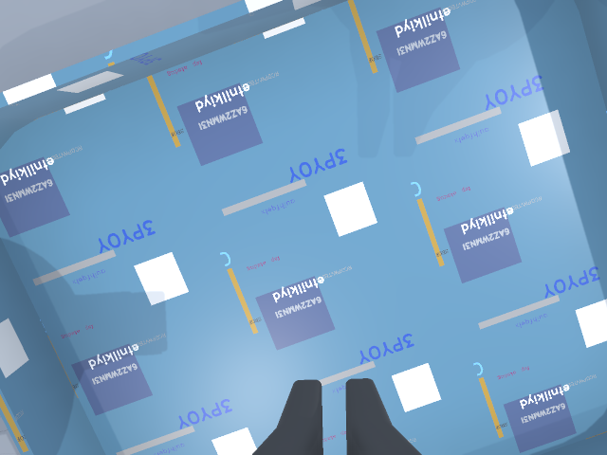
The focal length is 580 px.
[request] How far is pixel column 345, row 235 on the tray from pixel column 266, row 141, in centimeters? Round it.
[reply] 5 cm
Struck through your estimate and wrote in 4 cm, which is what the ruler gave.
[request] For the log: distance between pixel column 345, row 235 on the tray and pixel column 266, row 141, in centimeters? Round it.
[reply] 4 cm
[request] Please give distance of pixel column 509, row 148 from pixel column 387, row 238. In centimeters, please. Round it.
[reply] 5 cm
